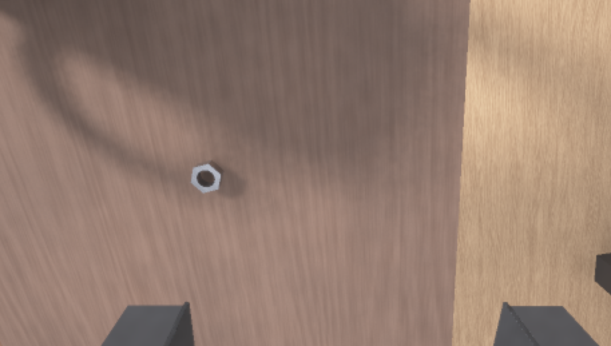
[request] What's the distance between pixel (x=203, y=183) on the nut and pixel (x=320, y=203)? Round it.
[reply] 6 centimeters.
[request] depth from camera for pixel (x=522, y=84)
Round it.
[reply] 104 centimeters.
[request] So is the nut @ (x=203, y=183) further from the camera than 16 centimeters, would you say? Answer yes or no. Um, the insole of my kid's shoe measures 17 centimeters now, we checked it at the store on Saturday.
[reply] Yes.
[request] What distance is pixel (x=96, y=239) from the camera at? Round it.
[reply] 21 centimeters.
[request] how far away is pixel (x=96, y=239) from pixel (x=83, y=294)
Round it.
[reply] 4 centimeters.
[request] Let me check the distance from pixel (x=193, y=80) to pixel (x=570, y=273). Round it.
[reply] 141 centimeters.
